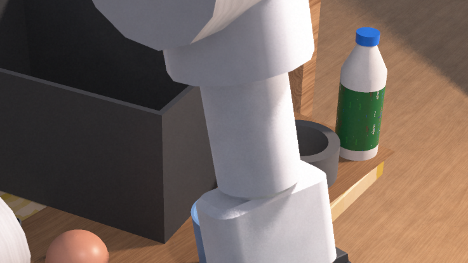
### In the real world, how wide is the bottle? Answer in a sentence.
The true width of the bottle is 0.058 metres.

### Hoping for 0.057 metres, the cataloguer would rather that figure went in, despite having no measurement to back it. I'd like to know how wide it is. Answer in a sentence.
In reality, the bottle is 0.058 metres wide.

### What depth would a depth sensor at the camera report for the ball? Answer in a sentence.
Measured from the camera, the ball is 0.957 metres away.

